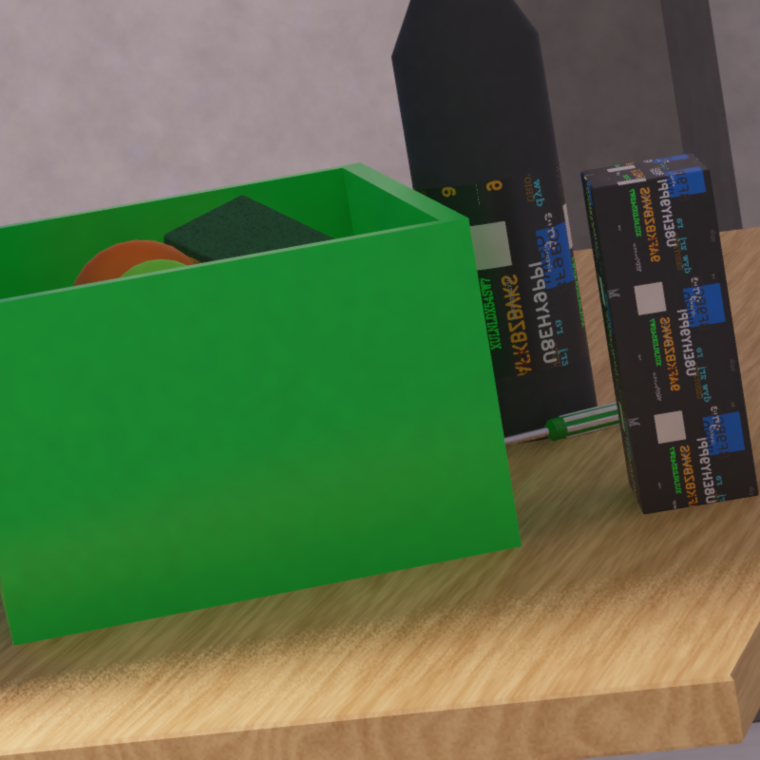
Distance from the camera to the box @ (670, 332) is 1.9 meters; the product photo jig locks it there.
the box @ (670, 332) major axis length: 0.18 meters
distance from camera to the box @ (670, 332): 1.9 meters
